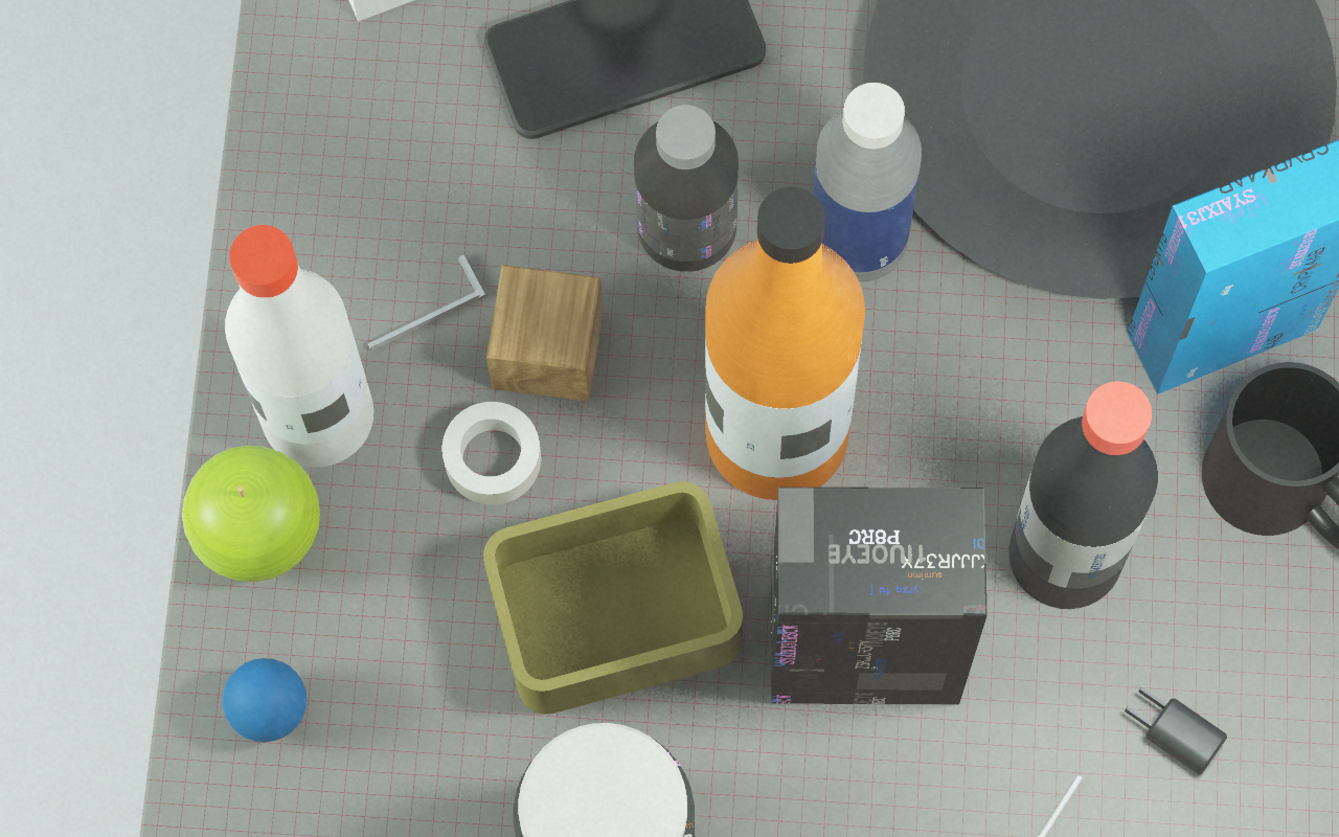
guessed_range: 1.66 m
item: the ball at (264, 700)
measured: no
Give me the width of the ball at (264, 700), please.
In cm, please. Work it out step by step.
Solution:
Distance from the camera ≈ 165.1 cm
Opposite edges: (222, 699), (305, 699)
Size in pixels = 305 - 222 = 83 px
Focal length ≈ 3260 px
Physical size = distance from the camera · size in pixels / focal length = 165.1 · 83 / 3260 = 4.2 cm
